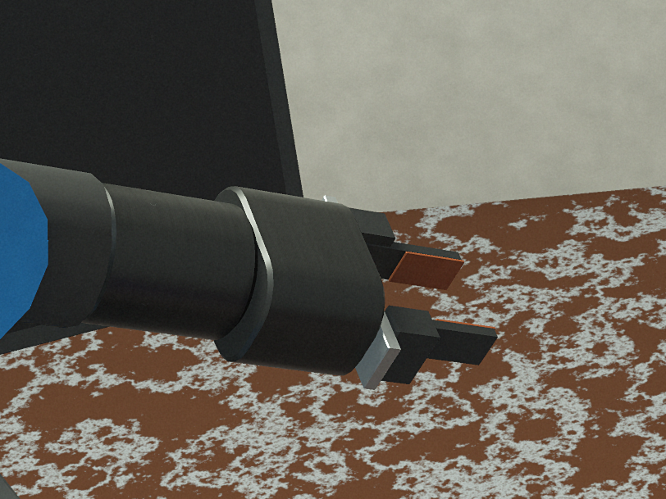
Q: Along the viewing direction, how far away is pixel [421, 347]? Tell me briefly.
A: The camera is separated from pixel [421, 347] by 98.2 centimetres.
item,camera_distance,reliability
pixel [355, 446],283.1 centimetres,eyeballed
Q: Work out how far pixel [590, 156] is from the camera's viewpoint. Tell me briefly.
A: The distance from the camera to pixel [590, 156] is 340.1 centimetres.
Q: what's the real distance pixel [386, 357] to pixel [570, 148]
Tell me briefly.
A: Between pixel [386, 357] and pixel [570, 148], the distance is 245.6 centimetres.
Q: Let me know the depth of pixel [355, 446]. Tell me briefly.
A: The range from the camera to pixel [355, 446] is 293.5 centimetres.
